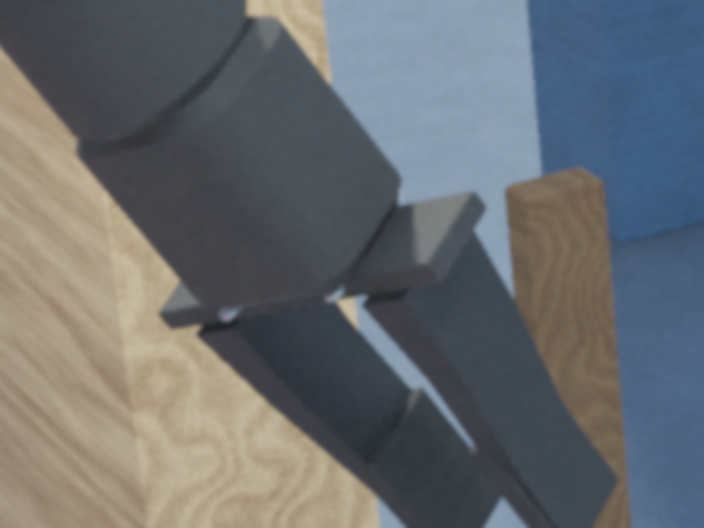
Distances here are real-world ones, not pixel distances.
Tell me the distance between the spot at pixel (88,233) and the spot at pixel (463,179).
2012 millimeters

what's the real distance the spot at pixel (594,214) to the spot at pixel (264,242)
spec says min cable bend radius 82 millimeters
1691 millimeters

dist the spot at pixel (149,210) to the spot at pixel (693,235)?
2699 millimeters

